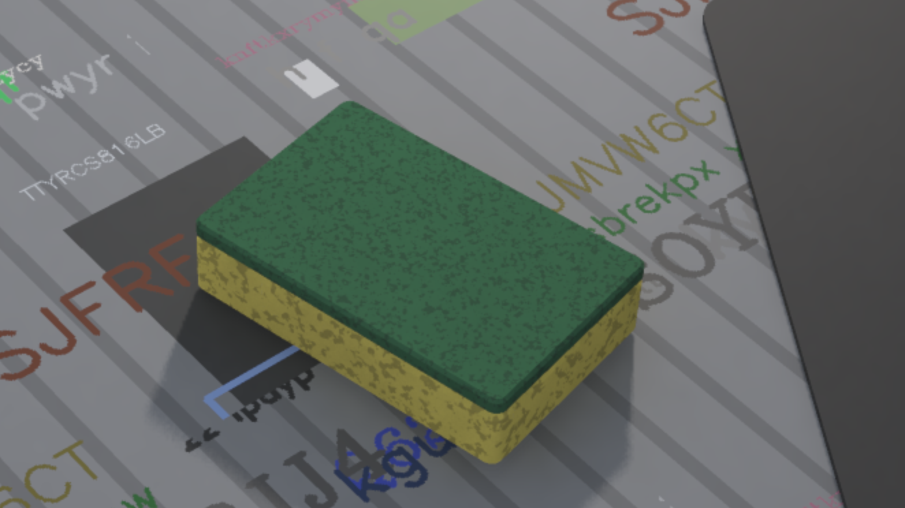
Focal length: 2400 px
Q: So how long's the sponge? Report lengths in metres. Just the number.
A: 0.114
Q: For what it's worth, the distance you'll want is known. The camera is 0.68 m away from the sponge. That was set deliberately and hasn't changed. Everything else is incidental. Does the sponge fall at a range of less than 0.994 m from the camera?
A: Yes
